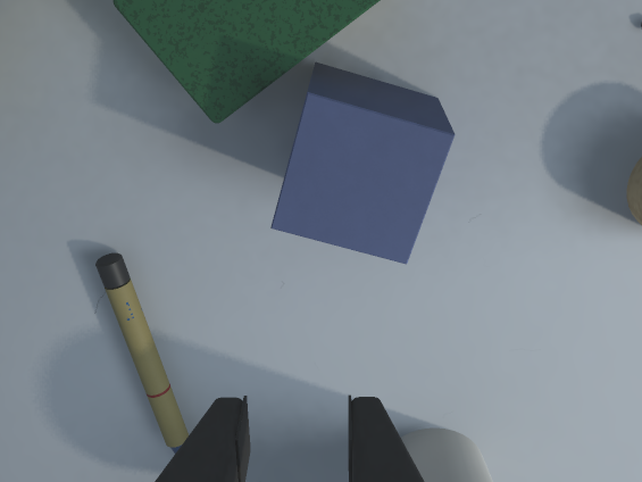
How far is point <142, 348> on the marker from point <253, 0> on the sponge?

0.185 m

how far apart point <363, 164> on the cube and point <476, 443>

0.206 m

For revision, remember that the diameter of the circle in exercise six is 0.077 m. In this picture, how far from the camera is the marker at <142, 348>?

0.345 m

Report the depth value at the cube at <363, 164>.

0.25 m

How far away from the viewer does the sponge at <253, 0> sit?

0.248 m

